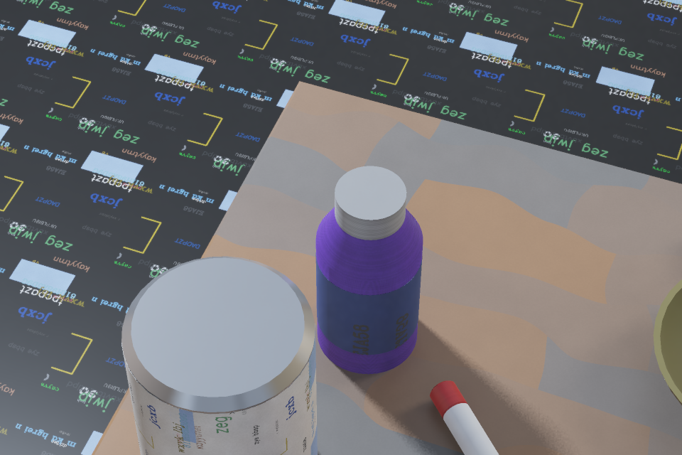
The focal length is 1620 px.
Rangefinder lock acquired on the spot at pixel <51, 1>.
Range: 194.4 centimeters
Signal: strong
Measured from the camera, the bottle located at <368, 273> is 68.2 centimeters away.
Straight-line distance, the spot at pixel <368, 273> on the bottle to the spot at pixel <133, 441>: 13.1 centimeters.
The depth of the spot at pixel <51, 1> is 194.4 centimeters.
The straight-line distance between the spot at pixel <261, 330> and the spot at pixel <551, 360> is 18 centimeters.
